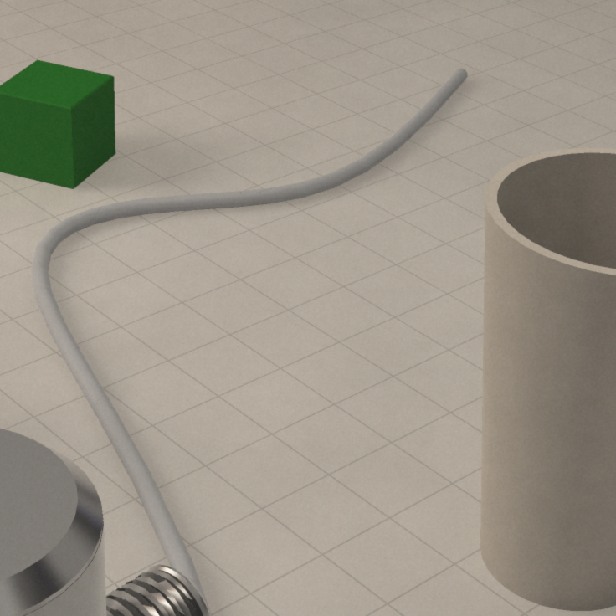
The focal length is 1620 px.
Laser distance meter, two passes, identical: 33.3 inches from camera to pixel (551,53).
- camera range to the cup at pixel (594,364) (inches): 16.6
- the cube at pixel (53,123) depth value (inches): 26.7
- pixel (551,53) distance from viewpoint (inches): 33.3
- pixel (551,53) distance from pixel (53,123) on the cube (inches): 11.5
